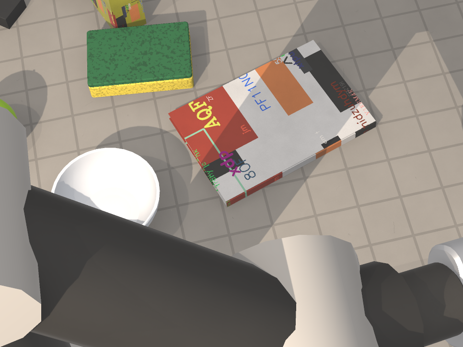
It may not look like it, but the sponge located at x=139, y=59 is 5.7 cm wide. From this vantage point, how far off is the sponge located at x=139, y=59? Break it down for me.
Real size = 5.7 cm (given)
Edge pixels: (135, 26), (141, 92)
Size in pixels = sqrt((141 - 135)^2 + (92 - 26)^2) = 66 px
Focal length ≈ 1040 px
Distance = focal length * real size / size in pixels = 1040 * 5.7 / 66 = 89.8 cm
